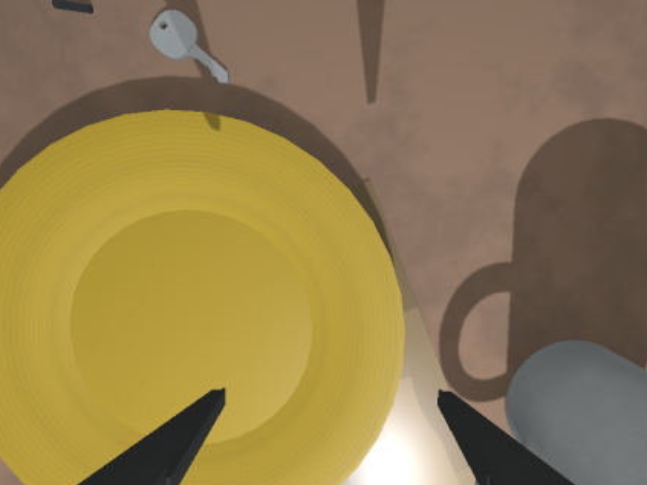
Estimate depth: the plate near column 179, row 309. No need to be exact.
Roughly 0.2 metres.

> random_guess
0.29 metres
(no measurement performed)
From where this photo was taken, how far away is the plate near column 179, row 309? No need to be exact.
Roughly 0.2 metres.

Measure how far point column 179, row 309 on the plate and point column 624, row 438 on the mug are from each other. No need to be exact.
About 0.2 metres.

